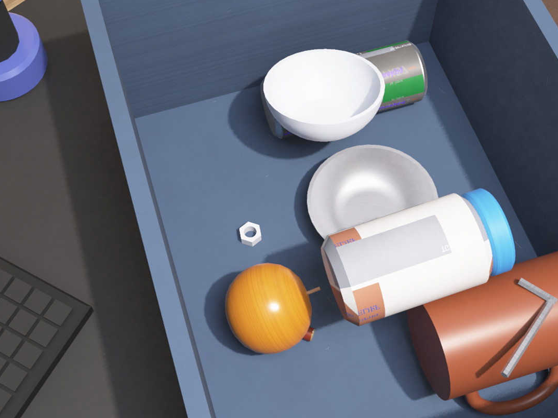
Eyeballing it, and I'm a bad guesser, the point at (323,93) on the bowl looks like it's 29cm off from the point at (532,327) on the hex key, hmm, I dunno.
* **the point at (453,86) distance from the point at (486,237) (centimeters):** 24.7
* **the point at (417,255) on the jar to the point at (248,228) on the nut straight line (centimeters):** 19.2
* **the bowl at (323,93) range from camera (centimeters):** 67.3
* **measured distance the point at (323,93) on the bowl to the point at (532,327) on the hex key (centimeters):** 25.7
